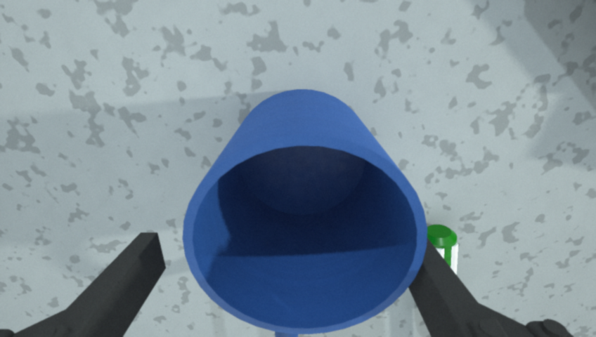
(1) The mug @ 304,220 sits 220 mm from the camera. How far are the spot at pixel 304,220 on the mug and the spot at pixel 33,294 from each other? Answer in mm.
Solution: 262
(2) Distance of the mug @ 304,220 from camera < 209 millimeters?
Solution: no
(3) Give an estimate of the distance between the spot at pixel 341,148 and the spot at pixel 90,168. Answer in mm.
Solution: 205
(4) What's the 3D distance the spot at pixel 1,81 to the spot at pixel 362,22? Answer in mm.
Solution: 237
